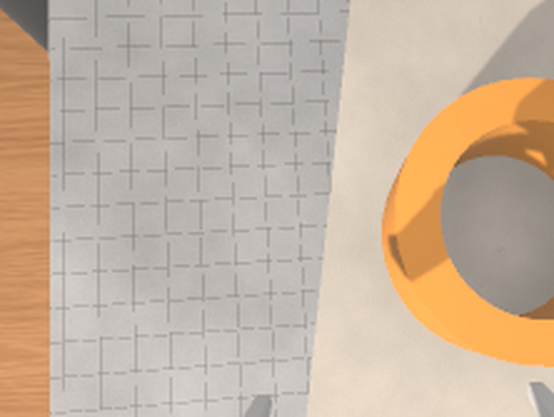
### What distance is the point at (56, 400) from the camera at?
Roughly 240 millimeters from the viewpoint.

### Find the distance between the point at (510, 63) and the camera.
247 millimeters, roughly.

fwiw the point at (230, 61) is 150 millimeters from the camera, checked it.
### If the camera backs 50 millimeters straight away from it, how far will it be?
It works out to 200 millimeters.

